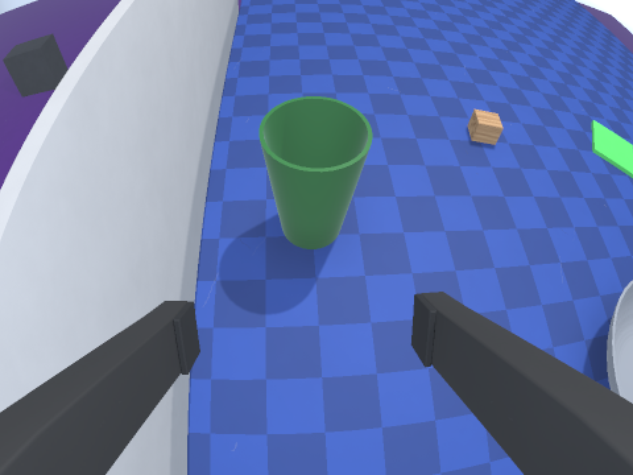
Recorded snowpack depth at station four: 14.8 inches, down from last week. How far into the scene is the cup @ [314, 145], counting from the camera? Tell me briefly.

About 11.9 inches.

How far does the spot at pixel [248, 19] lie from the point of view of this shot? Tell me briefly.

22.2 inches, roughly.

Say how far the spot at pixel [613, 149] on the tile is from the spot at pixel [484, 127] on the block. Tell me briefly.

10 inches or so.

